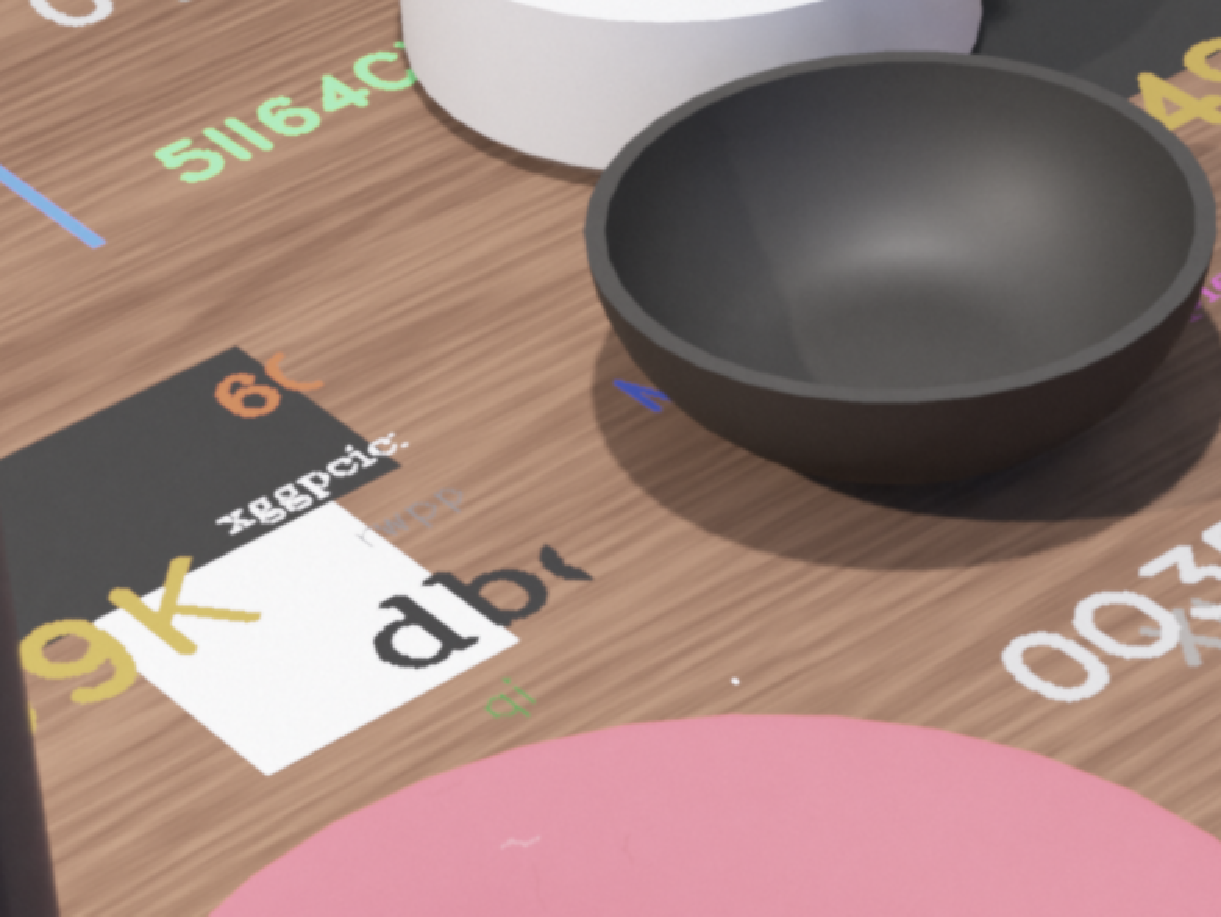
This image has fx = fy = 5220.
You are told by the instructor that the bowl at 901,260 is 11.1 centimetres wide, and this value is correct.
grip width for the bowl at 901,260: 11.1 centimetres
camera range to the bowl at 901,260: 99.5 centimetres
